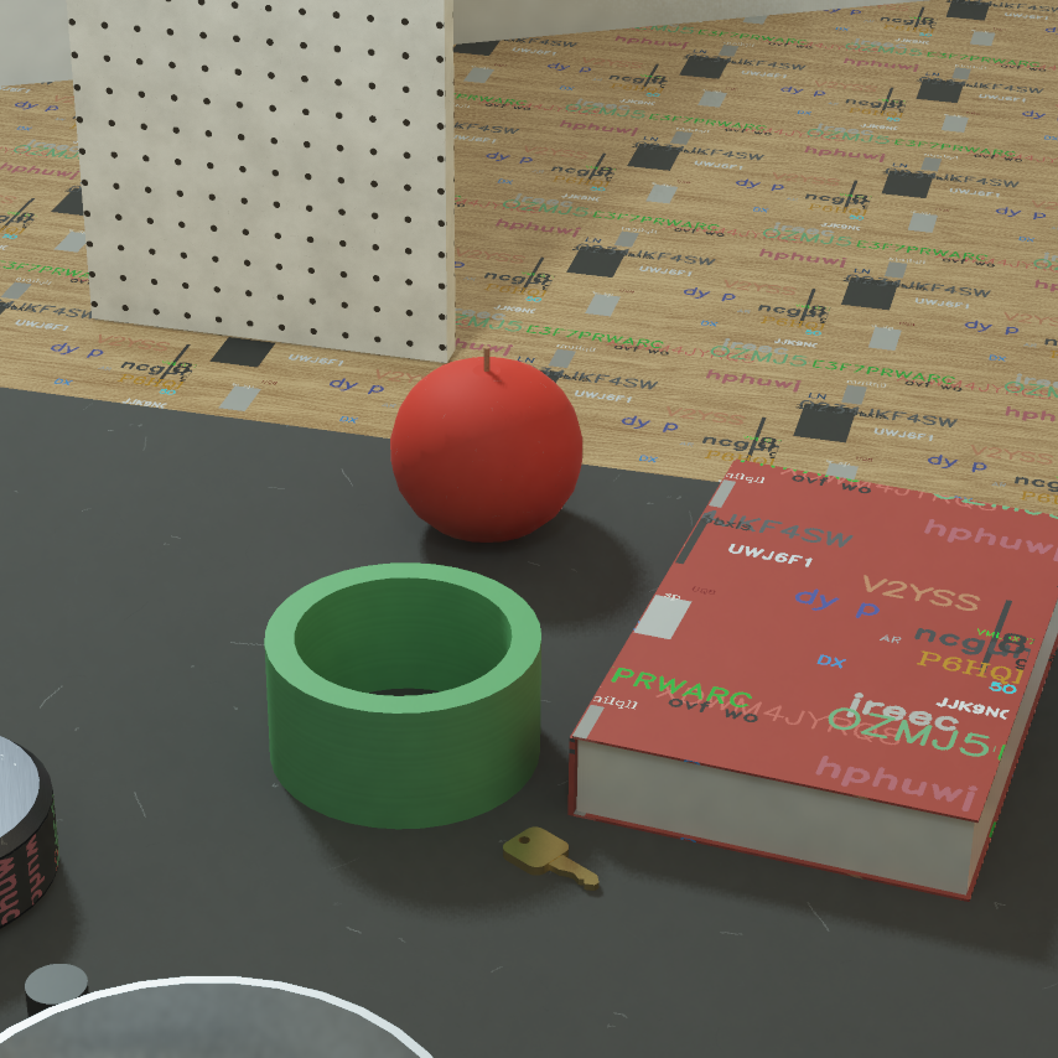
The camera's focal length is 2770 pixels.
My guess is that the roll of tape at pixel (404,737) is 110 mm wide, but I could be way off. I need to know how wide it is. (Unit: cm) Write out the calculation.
Distance: about 95.4 cm
Opposite edges: (268, 695), (540, 695)
Apparent size = 540 - 268 = 272 px
Real size = distance * apparent size / focal length = 95.4 * 272 / 2770 = 9.4 cm
